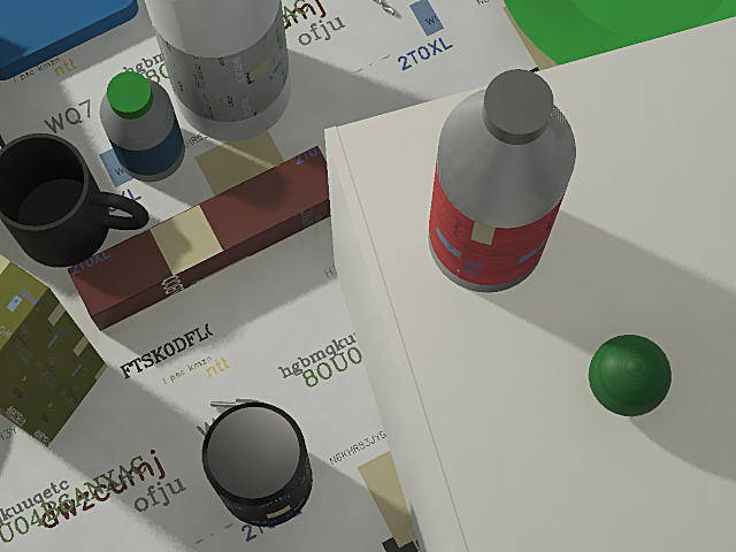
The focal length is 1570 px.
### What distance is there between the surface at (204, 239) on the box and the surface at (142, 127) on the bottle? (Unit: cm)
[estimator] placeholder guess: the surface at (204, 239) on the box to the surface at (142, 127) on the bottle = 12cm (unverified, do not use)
Approximately 9.2 cm.

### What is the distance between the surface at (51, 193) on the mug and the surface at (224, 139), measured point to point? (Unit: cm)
Approximately 13.4 cm.

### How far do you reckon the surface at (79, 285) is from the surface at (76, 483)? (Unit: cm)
Approximately 13.9 cm.

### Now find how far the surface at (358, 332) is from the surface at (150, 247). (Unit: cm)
Approximately 15.9 cm.

